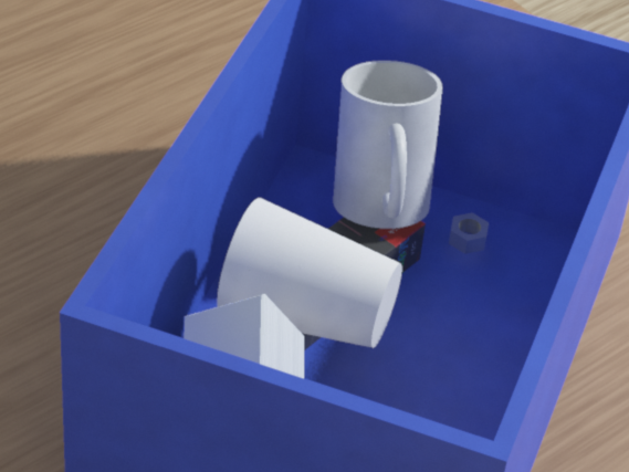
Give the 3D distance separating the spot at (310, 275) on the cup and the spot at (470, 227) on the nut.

Looks like 21.8 centimetres.

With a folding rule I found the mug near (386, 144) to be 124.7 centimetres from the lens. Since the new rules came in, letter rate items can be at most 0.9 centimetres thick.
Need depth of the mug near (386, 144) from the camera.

That's 124.7 centimetres.

